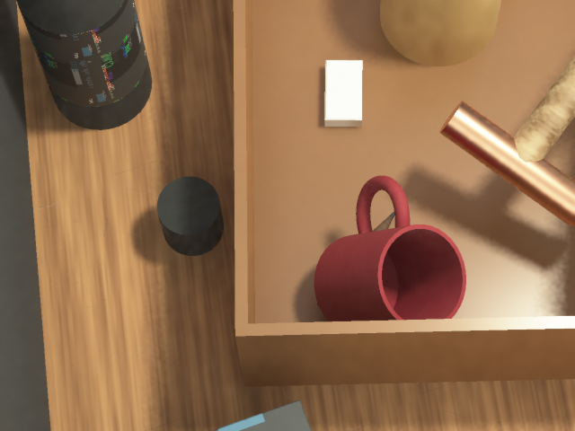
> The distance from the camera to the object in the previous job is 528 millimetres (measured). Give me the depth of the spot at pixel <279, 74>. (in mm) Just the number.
1170
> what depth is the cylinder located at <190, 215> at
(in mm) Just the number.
1086
